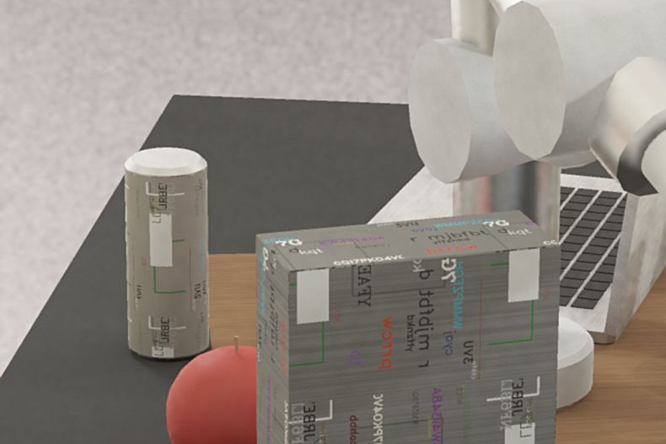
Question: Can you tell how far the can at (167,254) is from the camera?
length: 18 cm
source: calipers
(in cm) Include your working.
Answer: Actual span ≈ 18.0 cm (from the question)
Opposite edges: (165, 148), (168, 361)
Apparent span = √((168 − 165)² + (361 − 148)²) = 213 px
Focal length ≈ 2960 px
Depth = focal length × actual span / apparent span = 2960 × 18.0 / 213 = 250.1 cm
